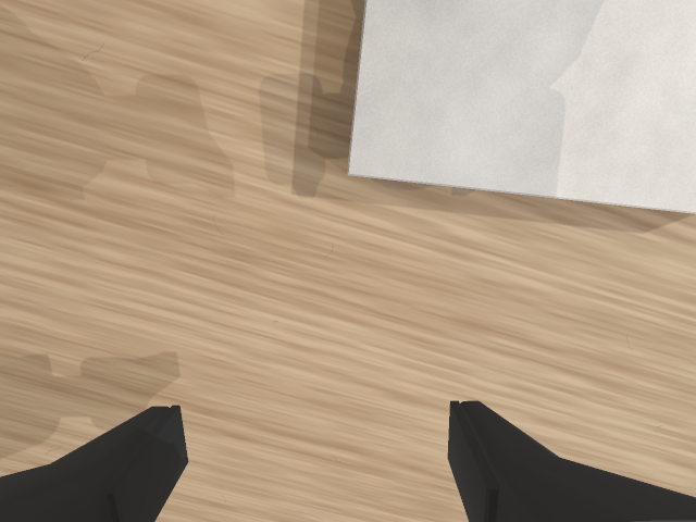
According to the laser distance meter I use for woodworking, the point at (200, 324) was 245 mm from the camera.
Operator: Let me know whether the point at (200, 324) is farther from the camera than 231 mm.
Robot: yes
